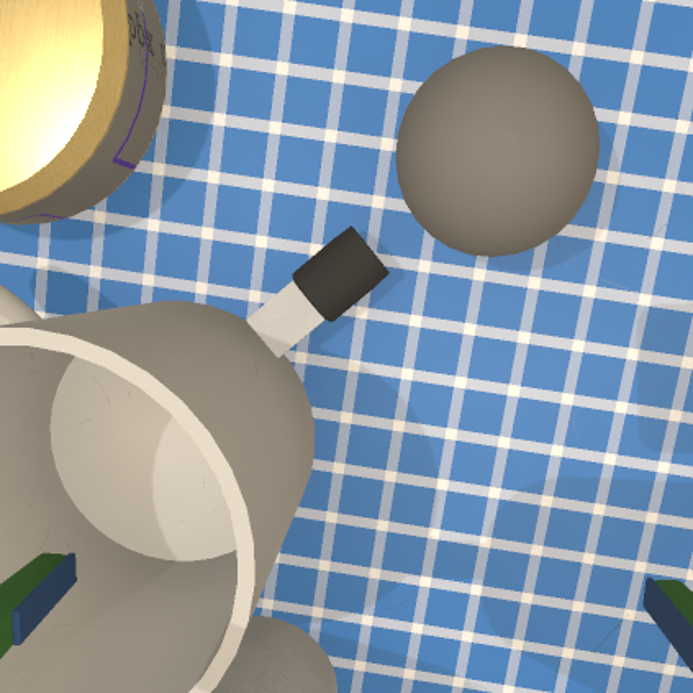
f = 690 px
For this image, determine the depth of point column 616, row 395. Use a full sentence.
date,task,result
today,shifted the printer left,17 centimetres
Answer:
The camera is separated from point column 616, row 395 by 19 centimetres.
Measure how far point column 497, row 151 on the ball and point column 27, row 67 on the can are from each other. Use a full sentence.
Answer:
The direct distance between point column 497, row 151 on the ball and point column 27, row 67 on the can works out to 11 centimetres.
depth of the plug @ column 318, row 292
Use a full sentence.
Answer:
The distance from the camera to the plug @ column 318, row 292 is 18 centimetres.
